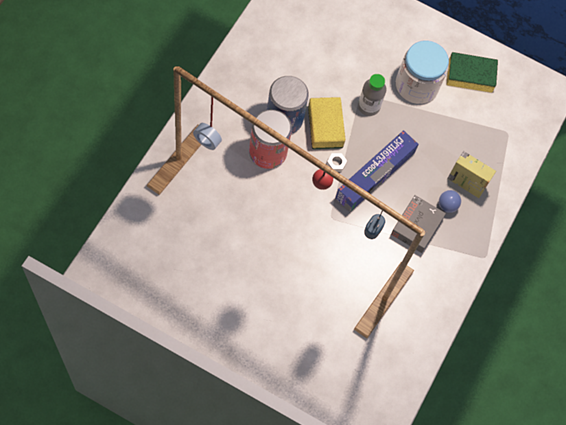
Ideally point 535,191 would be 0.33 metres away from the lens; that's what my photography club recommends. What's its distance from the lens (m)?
About 2.86 metres.
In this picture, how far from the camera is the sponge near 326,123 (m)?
About 2.06 metres.
